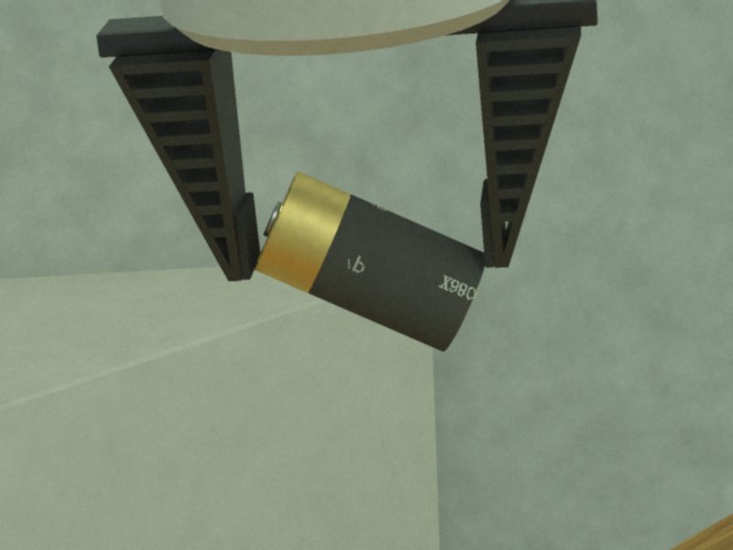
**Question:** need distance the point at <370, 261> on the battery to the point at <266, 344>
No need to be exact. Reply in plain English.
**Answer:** The distance from the point at <370, 261> on the battery to the point at <266, 344> is 80 inches.

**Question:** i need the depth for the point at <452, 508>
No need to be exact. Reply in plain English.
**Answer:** In camera coordinates, the point at <452, 508> has a depth of 114 inches.

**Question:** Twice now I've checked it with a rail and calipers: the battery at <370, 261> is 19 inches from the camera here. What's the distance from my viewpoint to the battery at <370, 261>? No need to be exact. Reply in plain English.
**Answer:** The battery at <370, 261> has a depth from the camera of 19 inches.

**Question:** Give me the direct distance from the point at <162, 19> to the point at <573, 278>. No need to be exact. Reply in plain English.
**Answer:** In the real scene, the point at <162, 19> and the point at <573, 278> are separated by 90 inches, point to point.

